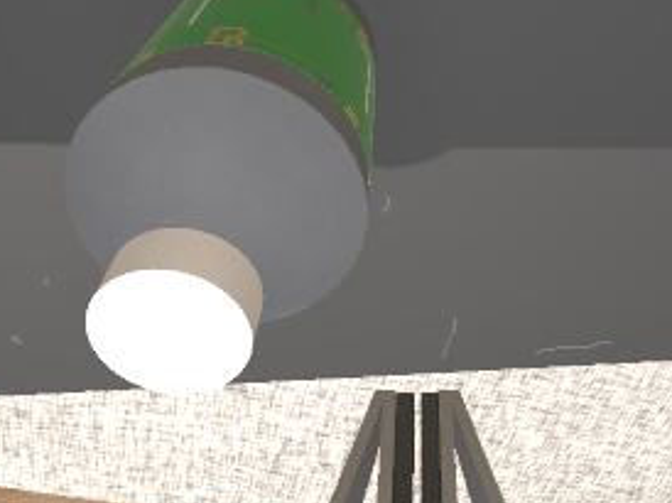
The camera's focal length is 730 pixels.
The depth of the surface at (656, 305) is 30 centimeters.
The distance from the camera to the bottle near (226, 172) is 15 centimeters.
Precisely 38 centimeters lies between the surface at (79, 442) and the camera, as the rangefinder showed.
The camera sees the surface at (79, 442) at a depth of 38 centimeters.
